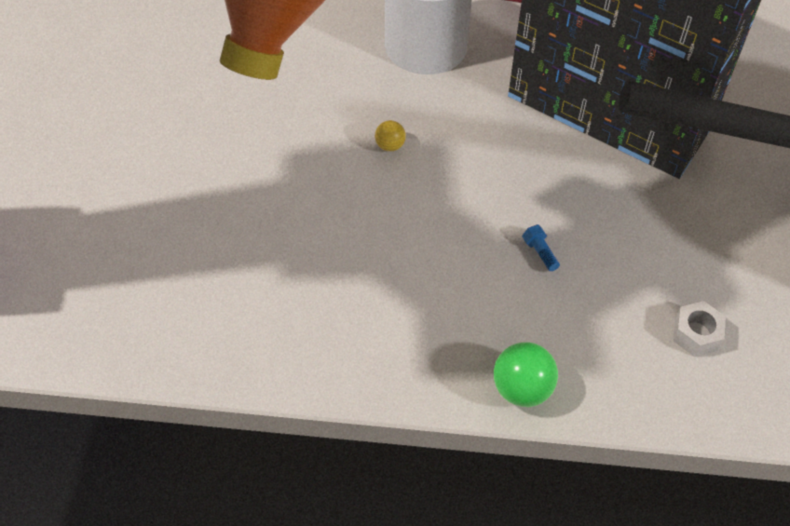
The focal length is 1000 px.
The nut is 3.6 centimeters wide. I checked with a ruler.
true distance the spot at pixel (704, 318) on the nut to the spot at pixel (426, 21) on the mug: 32.1 centimeters.
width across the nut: 3.6 centimeters.
